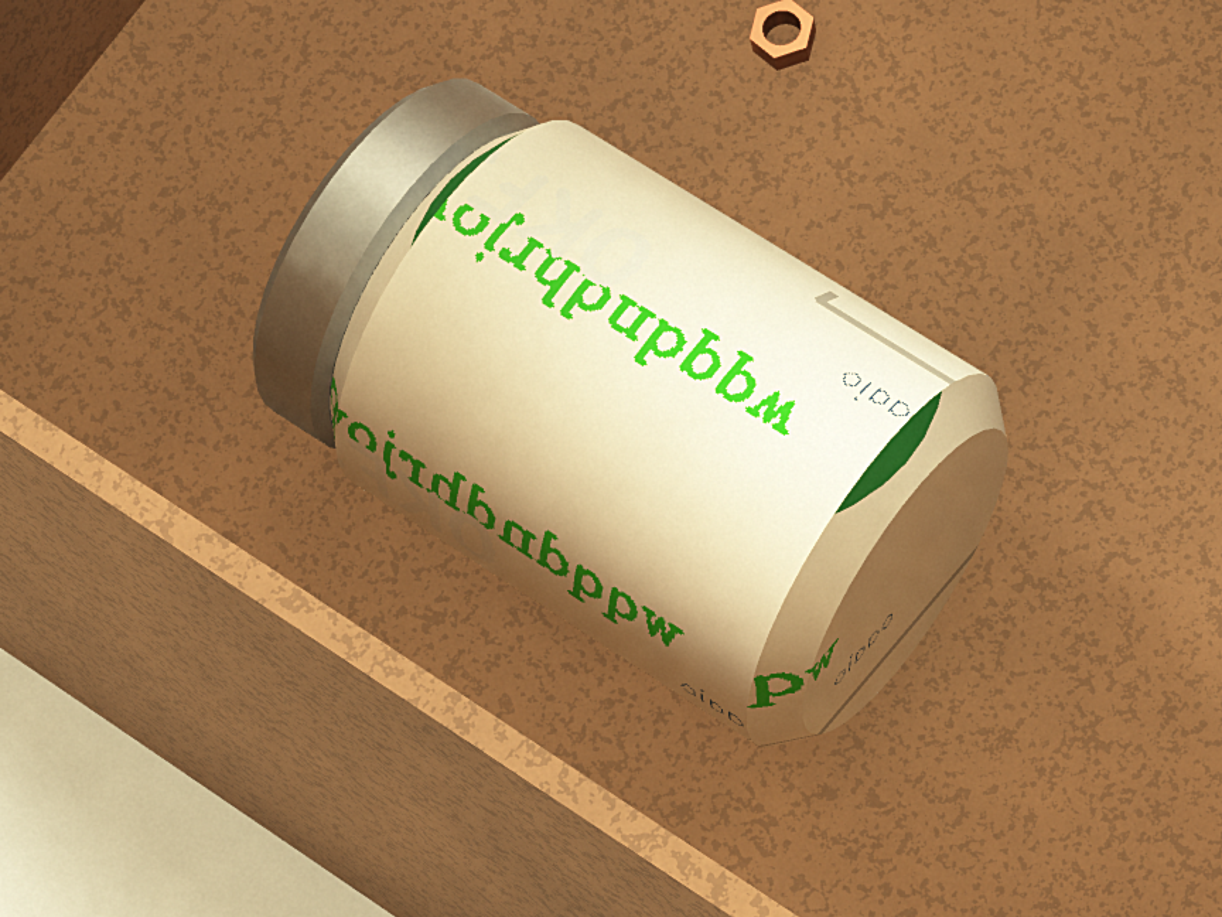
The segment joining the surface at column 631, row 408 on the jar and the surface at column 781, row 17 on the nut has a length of 11 cm.
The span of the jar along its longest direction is 12 cm.
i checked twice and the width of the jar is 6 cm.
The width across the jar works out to 6 cm.
